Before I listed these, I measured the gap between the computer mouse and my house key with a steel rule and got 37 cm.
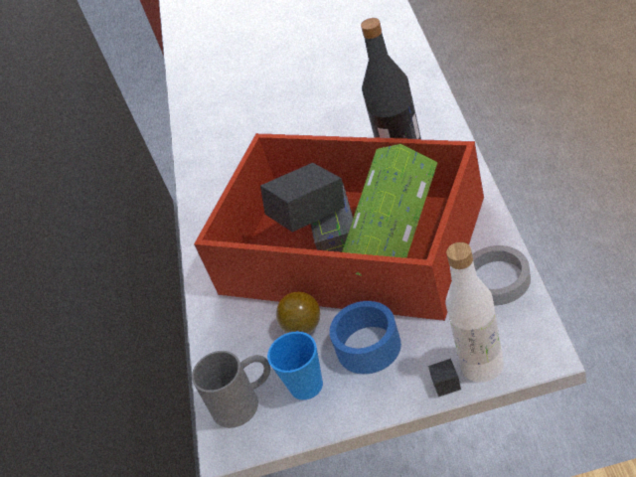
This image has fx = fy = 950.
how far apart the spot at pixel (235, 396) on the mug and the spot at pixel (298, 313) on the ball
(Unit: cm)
16 cm
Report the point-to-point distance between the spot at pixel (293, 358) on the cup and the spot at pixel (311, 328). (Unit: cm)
6 cm
